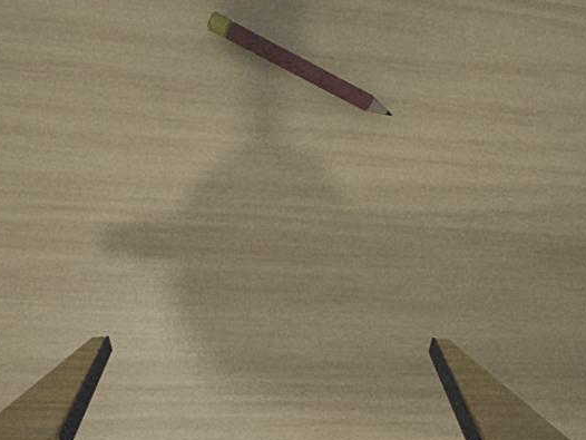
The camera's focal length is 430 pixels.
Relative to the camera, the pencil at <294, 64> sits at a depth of 177 mm.
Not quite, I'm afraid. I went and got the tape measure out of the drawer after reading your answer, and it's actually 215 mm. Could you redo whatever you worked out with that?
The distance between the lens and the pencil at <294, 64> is 215 mm.
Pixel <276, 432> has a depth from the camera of 229 mm.
